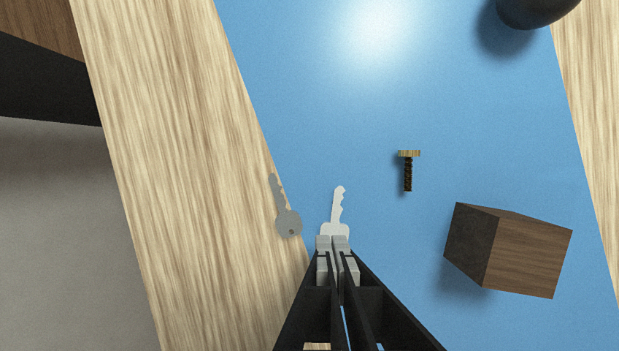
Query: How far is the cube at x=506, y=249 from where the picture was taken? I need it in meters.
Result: Roughly 0.14 m.
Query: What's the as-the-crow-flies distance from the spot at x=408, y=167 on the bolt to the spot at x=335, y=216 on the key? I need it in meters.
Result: 0.062 m
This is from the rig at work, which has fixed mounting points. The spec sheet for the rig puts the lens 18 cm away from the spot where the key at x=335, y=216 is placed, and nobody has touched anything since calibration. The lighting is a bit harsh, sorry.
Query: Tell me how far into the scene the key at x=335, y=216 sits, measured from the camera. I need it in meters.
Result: 0.18 m from the camera.
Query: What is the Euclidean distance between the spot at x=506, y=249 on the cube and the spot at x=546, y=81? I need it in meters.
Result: 0.124 m
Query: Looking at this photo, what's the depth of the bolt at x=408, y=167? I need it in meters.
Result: 0.169 m.
